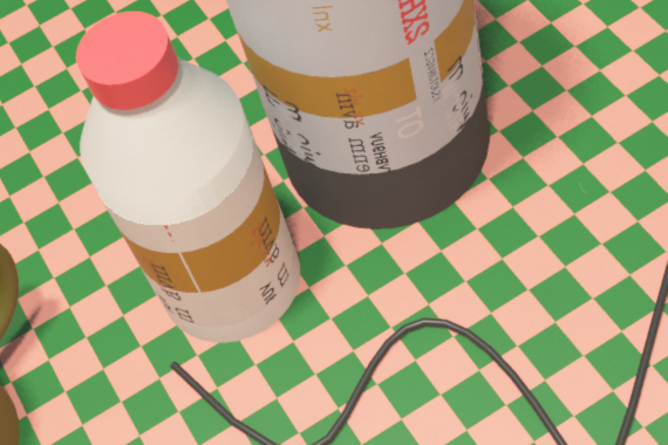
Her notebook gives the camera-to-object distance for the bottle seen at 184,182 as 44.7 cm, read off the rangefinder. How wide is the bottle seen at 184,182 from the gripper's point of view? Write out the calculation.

Depth = 44.7 cm (from the question)
Opposite edges: (106, 205), (257, 147)
Apparent size = √((257 - 106)² + (205 - 147)²) = 162 px
Focal length ≈ 1290 px
Physical size = depth × apparent size / focal length = 44.7 × 162 / 1290 = 5.6 cm
